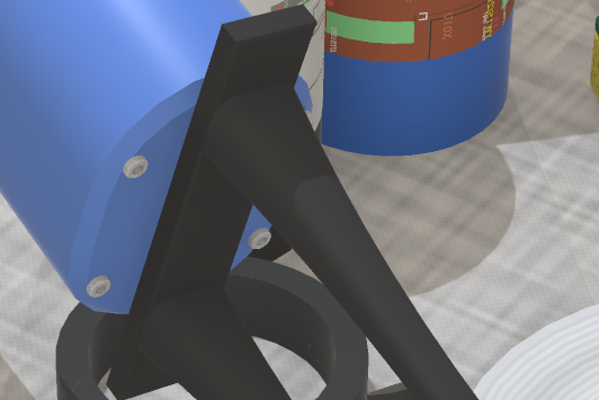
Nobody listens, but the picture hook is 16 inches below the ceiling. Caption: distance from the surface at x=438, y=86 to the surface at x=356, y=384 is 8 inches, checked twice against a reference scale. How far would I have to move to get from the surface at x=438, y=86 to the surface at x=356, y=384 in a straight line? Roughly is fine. 8 inches
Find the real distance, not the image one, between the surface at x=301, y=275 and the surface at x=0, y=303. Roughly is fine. 5 inches
